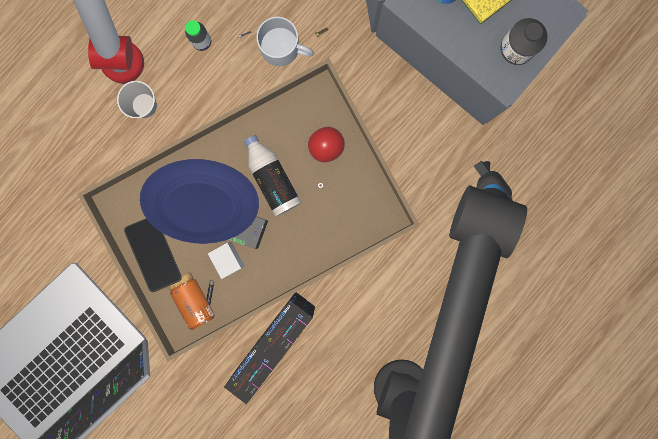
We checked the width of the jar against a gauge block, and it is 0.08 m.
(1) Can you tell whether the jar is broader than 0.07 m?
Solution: Yes
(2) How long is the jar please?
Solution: About 0.13 m
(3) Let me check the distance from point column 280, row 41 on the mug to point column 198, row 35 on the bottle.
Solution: About 0.26 m
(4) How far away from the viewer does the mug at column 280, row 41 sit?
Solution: About 2.65 m
